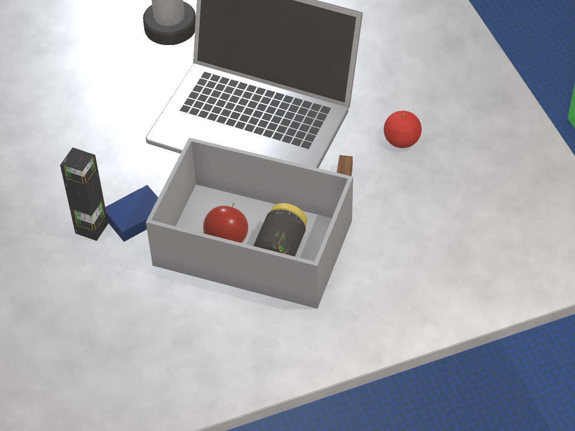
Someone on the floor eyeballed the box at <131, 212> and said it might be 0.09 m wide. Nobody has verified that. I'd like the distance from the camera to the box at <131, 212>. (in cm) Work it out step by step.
Real span ≈ 9.0 cm
Opposite edges: (111, 226), (155, 201)
Span in the image = √((155 − 111)² + (226 − 201)²) = 51 px
Focal length ≈ 1390 px
Distance = focal length × real span / span in the image = 1390 × 9.0 / 51 = 245.3 cm
